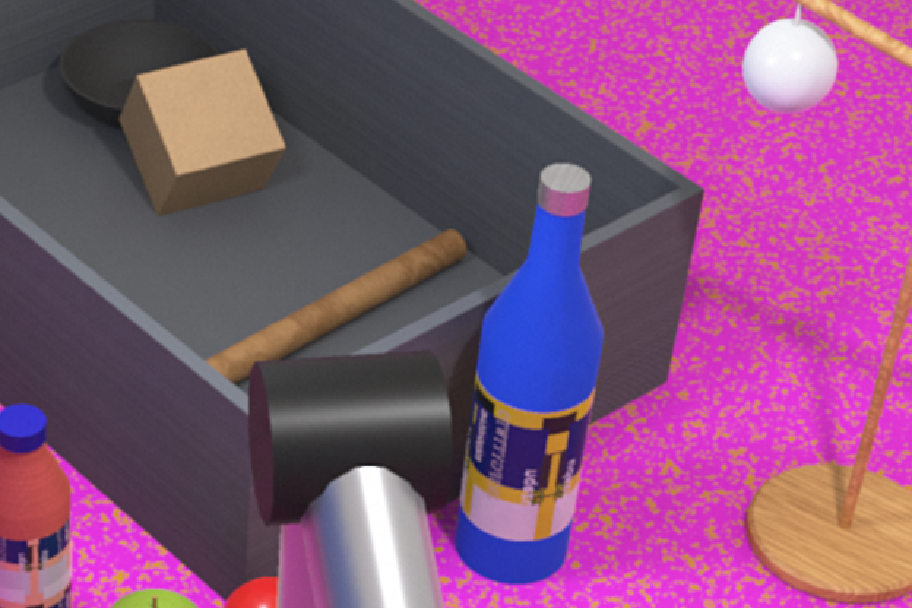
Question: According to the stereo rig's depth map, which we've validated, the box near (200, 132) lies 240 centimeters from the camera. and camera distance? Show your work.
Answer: Distance ≈ 240.0 cm (as stated)
No estimate is needed, so the answer is 240.0 cm.
